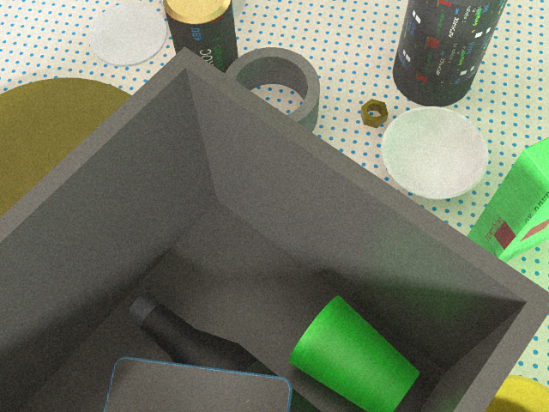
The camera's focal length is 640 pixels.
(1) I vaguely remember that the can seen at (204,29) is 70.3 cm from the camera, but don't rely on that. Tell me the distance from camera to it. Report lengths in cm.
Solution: 61 cm
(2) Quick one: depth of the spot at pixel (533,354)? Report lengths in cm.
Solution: 58.1 cm
